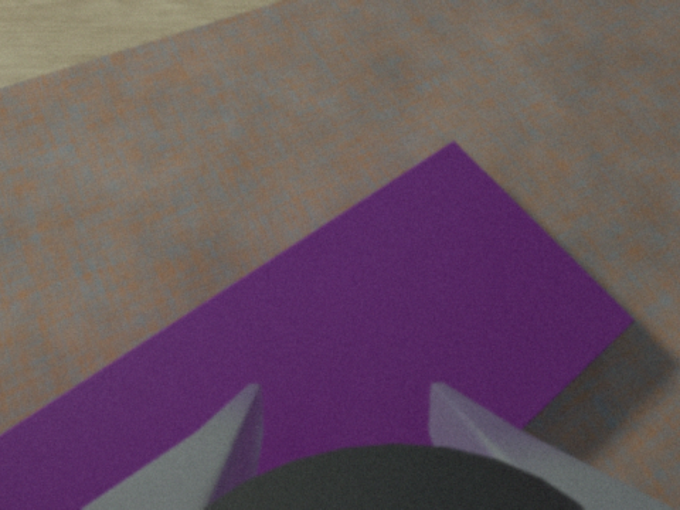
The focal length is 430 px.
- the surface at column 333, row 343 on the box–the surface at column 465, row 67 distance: 19.5cm
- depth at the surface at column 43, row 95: 22.9cm
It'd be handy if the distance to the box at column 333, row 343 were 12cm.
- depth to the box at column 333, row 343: 17.2cm
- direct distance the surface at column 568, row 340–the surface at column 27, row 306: 23.4cm
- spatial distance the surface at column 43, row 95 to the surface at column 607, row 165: 31.6cm
